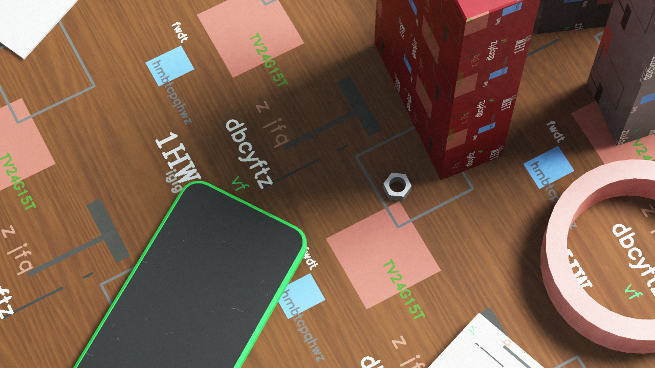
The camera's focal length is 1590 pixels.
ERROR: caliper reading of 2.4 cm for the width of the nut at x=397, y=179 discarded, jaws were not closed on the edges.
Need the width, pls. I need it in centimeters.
Close to 1.5 cm.

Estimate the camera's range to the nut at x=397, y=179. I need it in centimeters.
83.9 cm from the camera.

